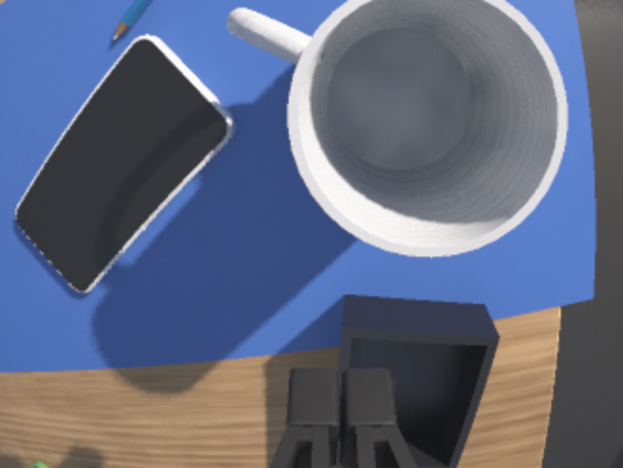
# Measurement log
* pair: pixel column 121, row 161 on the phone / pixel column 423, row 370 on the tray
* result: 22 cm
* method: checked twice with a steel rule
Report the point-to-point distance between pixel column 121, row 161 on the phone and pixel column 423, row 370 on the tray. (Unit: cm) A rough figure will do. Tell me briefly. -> Straight line: 22 cm.
